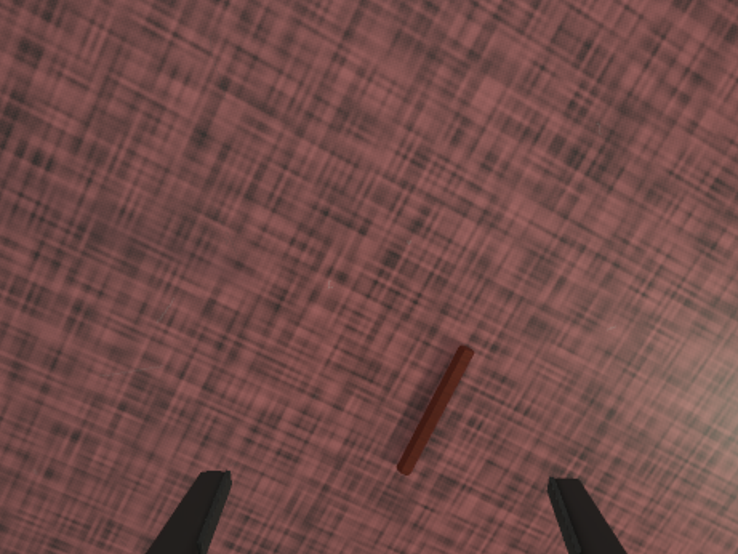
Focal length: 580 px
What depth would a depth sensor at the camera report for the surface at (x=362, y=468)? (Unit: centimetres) 20.1
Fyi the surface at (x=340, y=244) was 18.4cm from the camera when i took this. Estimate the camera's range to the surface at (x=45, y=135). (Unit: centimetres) 17.3
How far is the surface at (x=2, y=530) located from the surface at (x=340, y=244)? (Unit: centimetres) 15.1
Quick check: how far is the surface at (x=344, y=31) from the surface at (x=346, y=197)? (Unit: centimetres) 4.8
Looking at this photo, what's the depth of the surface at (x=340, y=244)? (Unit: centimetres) 18.4
